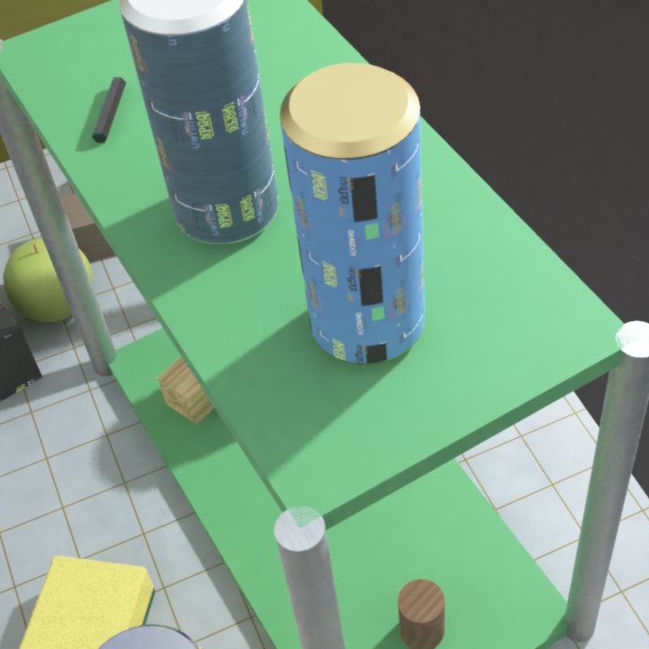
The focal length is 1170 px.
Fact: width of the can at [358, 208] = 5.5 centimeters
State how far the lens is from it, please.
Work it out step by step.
Physical size ≈ 5.5 cm (your figure)
Opposite edges: (294, 222), (421, 204)
Size in pixels = √((421 - 294)² + (222 - 204)²) = 128 px
Depth = focal length × physical size / size in pixels = 1170 × 5.5 / 128 = 50.3 cm
